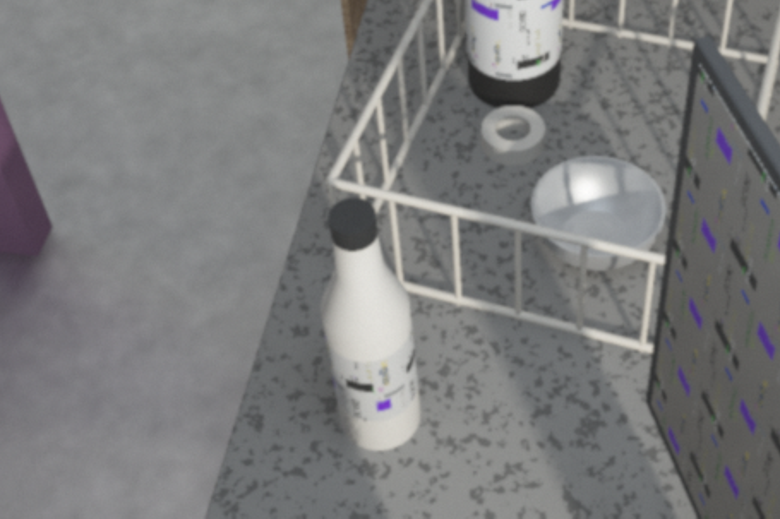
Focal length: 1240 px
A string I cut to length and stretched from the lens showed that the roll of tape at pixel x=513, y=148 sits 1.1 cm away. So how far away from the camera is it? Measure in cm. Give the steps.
1.1 cm can't be right, so I'll go by the picture.
Physical size ≈ 5.5 cm
Opposite edges: (482, 136), (544, 136)
Apparent size = 544 - 482 = 62 px
Distance from the camera = focal length · physical size / apparent size = 1240 · 5.5 / 62 = 110.0 cm
